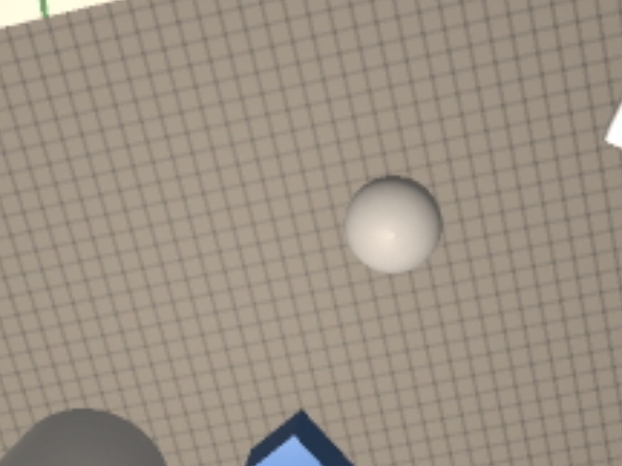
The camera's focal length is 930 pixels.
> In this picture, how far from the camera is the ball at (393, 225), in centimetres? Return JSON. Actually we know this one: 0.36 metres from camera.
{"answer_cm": 36}
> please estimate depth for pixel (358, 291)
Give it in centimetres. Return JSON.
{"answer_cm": 40.8}
